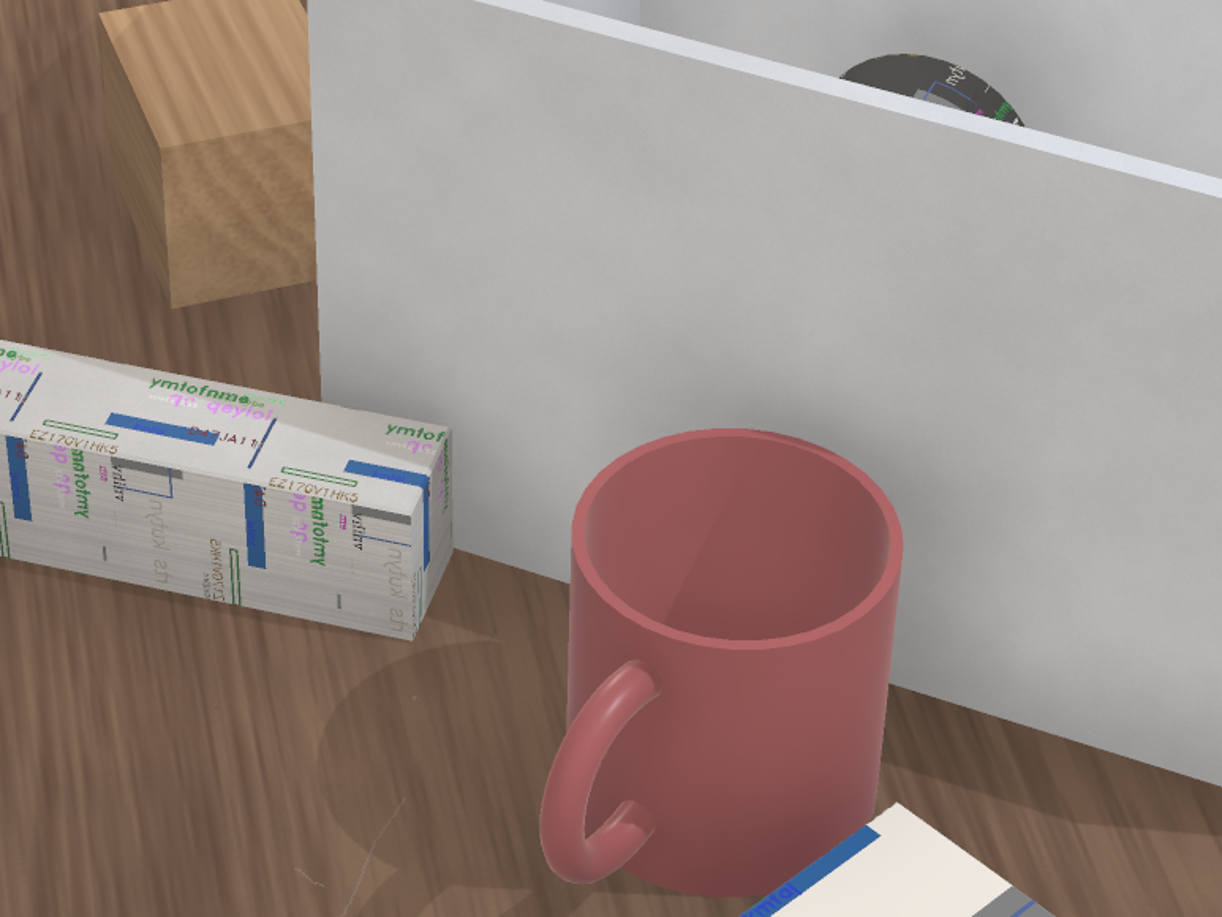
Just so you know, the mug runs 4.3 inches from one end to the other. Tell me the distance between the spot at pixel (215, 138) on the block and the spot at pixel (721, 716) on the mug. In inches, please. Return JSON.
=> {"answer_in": 10.2}
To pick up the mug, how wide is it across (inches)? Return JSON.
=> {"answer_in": 2.9}
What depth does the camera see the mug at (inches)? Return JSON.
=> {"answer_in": 31.8}
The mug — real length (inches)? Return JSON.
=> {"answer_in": 4.3}
